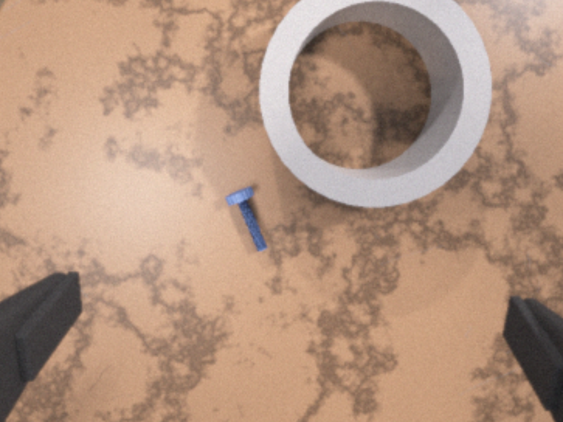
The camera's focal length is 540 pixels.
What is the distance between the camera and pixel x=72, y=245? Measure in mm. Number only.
285
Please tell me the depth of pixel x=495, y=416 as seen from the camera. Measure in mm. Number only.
305
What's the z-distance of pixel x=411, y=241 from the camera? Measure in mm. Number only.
287
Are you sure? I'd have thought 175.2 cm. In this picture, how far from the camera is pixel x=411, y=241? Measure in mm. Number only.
287
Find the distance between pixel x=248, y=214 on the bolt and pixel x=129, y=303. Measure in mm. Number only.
81
